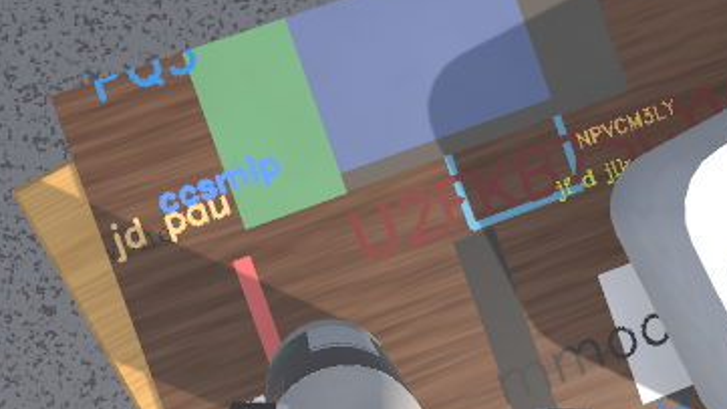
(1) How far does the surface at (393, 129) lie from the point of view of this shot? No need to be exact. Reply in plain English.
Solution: Maybe 0.3 metres.
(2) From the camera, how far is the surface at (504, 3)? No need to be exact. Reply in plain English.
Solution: Around 0.3 metres.
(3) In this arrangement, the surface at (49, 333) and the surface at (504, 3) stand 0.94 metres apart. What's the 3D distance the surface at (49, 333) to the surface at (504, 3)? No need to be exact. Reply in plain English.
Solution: According to the information above, 0.94 metres.
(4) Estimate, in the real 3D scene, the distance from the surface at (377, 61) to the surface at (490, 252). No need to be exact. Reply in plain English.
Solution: Straight line: 0.08 metres.
